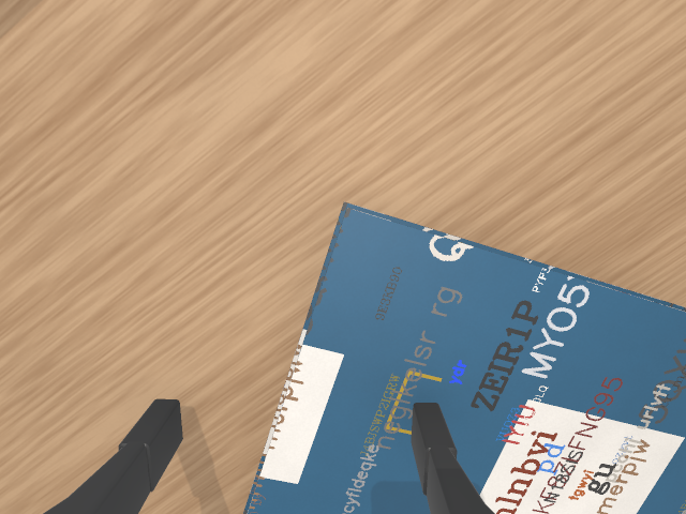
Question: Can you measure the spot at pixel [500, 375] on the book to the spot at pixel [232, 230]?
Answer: 107 millimeters

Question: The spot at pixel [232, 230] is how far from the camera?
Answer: 135 millimeters

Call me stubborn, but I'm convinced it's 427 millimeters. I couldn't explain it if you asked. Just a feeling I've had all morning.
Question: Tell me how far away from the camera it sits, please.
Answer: 135 millimeters

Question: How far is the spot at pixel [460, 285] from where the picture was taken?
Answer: 134 millimeters

